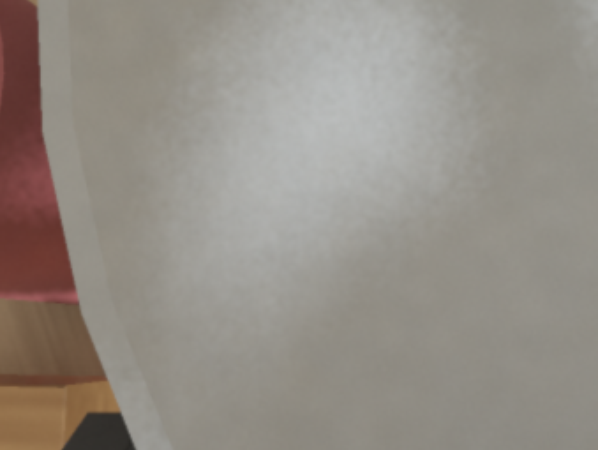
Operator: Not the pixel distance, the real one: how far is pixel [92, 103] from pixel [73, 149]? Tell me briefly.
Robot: In the real scene, pixel [92, 103] and pixel [73, 149] are separated by 6 millimetres, point to point.
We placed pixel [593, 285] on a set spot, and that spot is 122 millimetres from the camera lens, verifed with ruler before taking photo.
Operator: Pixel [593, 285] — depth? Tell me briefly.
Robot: The depth of pixel [593, 285] is 122 millimetres.
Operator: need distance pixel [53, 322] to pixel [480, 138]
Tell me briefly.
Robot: A straight line from pixel [53, 322] to pixel [480, 138] would be 88 millimetres long.
